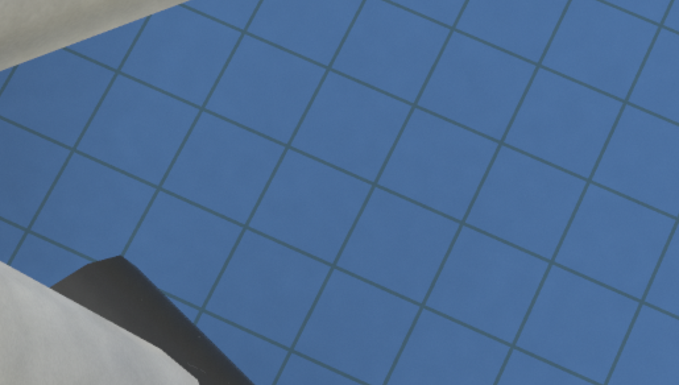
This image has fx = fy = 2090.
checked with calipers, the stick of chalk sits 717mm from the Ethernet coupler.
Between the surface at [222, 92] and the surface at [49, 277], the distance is 94mm.
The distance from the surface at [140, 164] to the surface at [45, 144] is 36mm.
